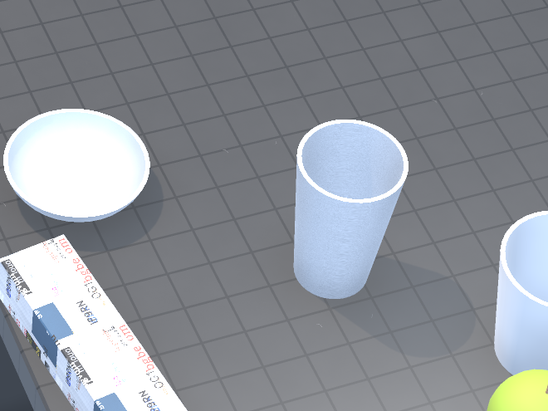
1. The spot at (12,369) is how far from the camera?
267 cm
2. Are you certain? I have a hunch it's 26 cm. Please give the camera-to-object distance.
267 cm
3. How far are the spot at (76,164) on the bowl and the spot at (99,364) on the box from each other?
20 cm
